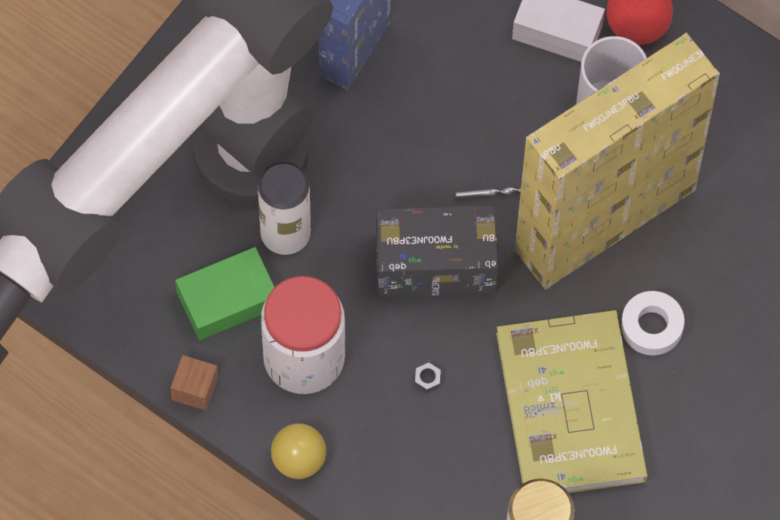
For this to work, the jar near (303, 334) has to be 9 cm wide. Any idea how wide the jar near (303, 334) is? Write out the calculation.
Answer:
Depth ≈ 396.0 cm
Edges: (262, 335), (344, 334)
Apparent size = √((344 − 262)² + (335 − 334)²) = 82 px
Focal length ≈ 3900 px
Physical size = depth × apparent size / focal length = 396.0 × 82 / 3900 = 8.3 cm
